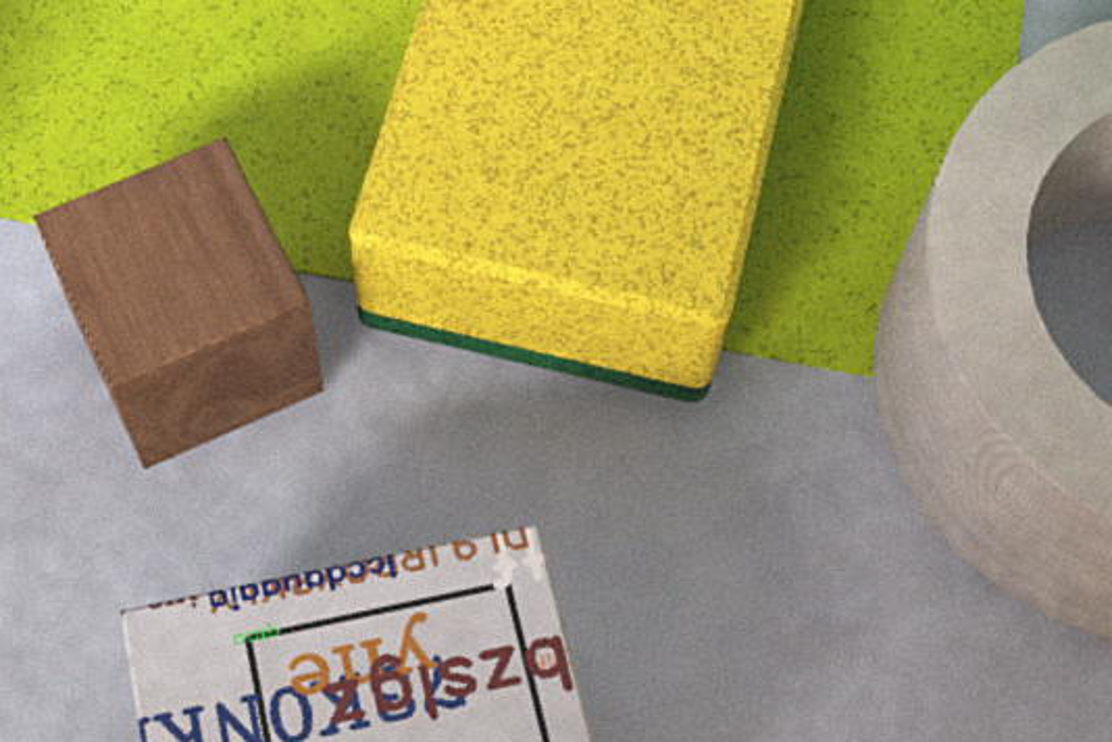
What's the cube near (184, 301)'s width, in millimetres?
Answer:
39 millimeters
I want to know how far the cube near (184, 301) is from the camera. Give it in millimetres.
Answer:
348 millimeters
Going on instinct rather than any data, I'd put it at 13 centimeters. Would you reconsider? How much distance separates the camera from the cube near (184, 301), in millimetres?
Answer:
348 millimeters
